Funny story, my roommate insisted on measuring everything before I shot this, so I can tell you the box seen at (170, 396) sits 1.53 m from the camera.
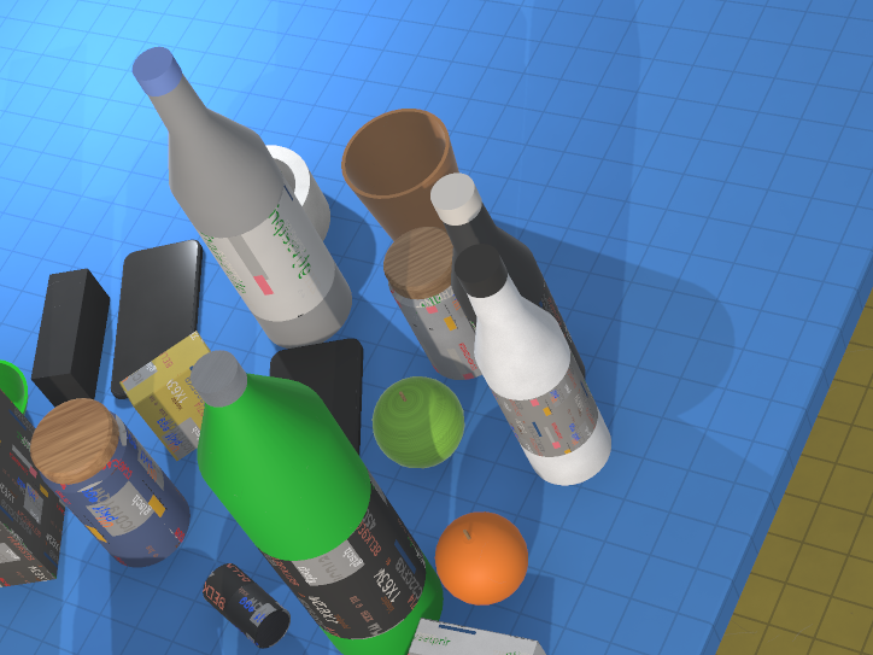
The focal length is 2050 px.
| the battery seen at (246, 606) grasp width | 0.03 m. |
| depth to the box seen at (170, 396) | 1.53 m. |
